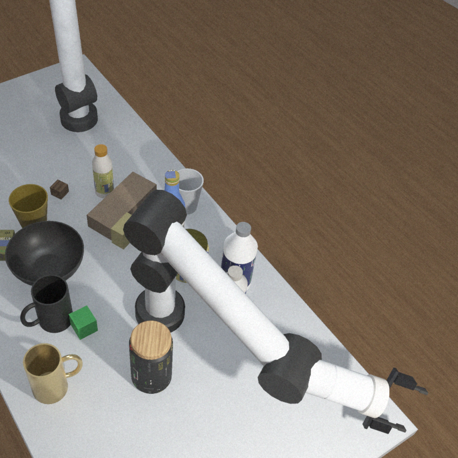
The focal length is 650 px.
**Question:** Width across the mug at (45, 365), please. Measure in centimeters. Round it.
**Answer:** approximately 10 centimeters

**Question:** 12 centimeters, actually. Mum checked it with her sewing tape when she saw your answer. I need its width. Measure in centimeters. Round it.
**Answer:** 12 centimeters

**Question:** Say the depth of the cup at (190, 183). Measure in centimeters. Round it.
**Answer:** approximately 196 centimeters

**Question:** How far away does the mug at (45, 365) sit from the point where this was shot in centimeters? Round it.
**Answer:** approximately 159 centimeters

